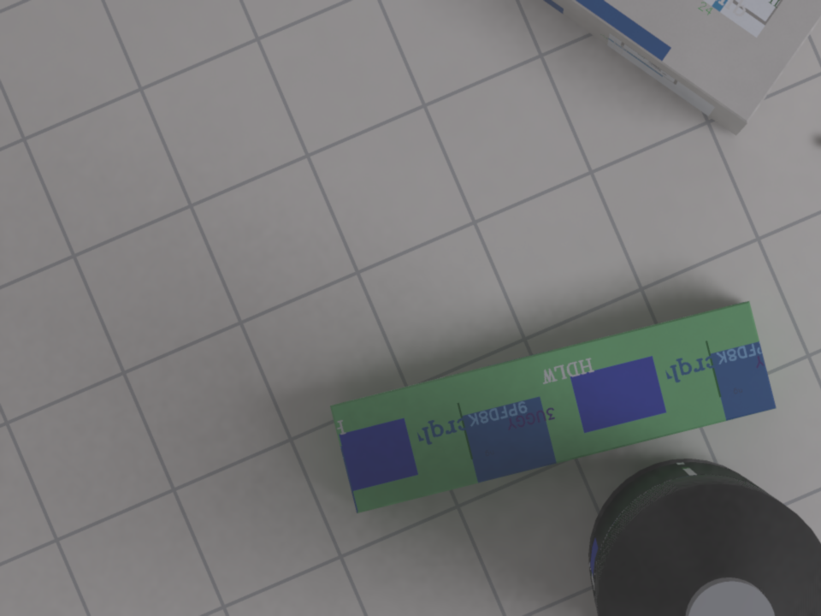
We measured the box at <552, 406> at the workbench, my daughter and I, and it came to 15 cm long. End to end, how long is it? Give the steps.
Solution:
Actual span = 15.0 cm (given)
Answer: 15.0 cm
